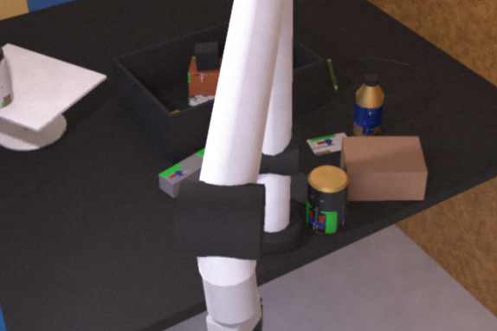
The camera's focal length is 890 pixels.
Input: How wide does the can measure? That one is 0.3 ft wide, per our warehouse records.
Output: 0.3 ft
